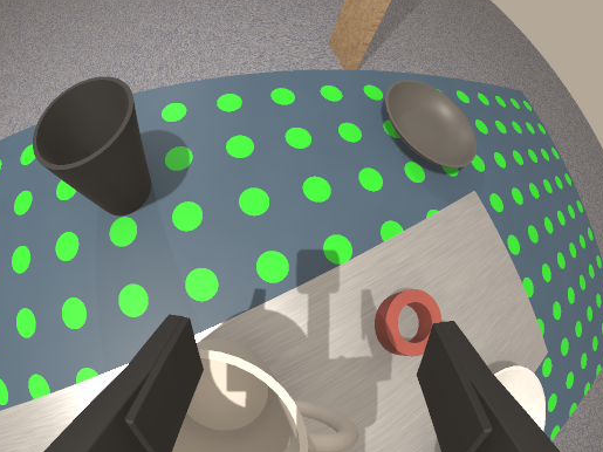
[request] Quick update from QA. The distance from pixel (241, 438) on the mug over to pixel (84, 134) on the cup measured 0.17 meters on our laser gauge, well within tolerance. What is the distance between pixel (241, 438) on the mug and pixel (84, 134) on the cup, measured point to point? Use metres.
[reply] 0.17 meters
